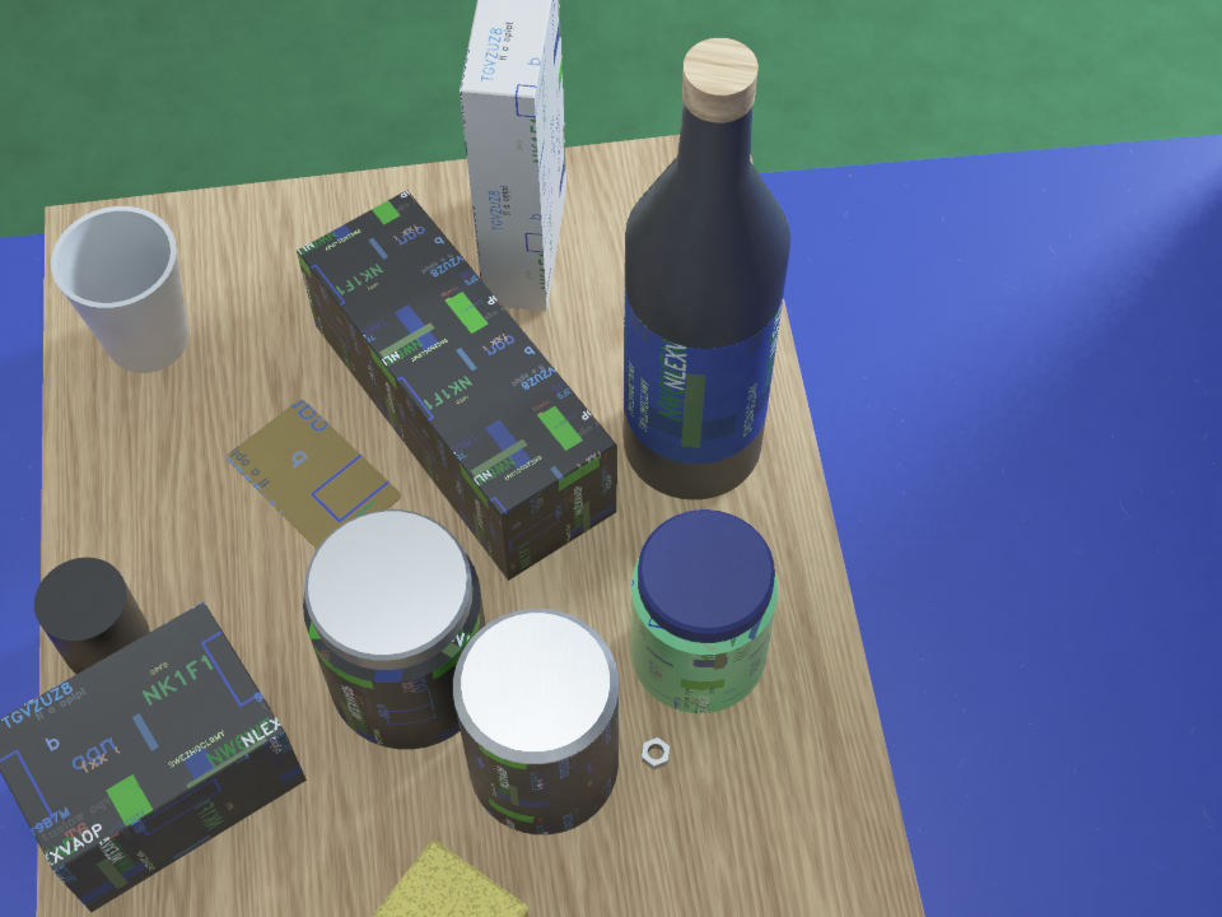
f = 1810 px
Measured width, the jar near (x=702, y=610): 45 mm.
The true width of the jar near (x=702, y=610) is 45 mm.
